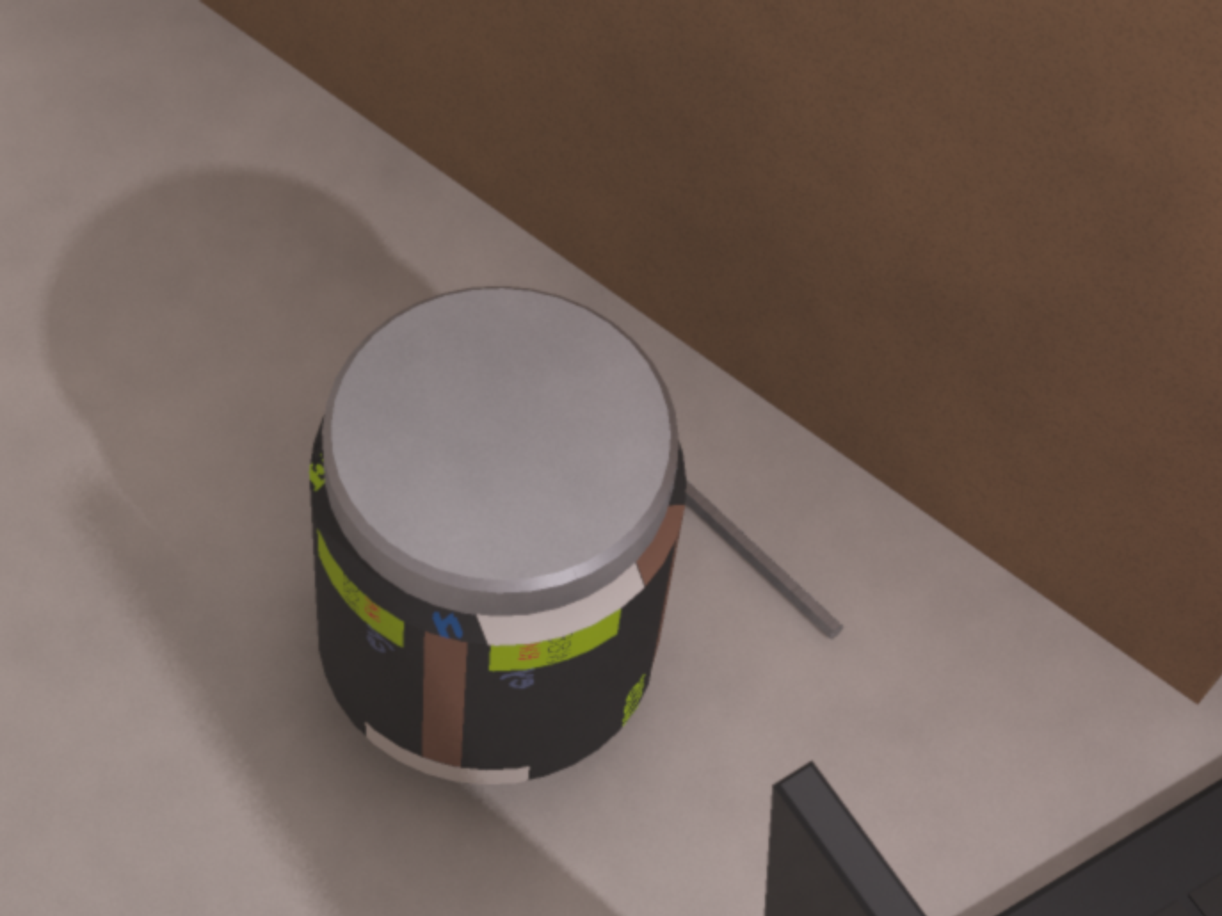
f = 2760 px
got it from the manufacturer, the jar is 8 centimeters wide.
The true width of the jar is 8 centimeters.
